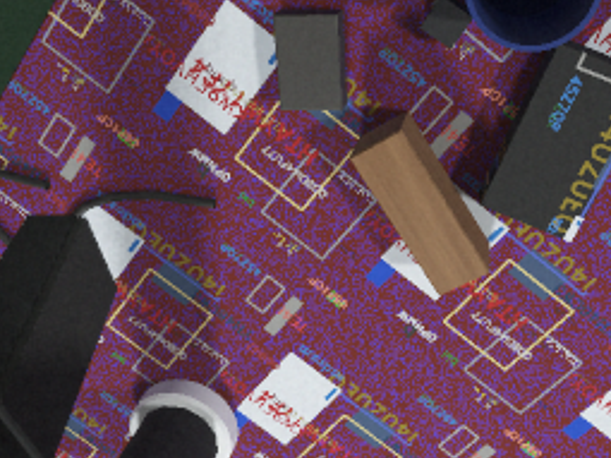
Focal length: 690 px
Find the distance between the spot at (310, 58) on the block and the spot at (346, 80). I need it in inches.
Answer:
Around 1.3 in.
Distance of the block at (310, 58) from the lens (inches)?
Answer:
Around 17 in.
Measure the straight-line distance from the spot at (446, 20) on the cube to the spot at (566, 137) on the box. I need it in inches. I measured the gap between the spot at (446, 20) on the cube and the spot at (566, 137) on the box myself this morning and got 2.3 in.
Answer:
2.3 in.
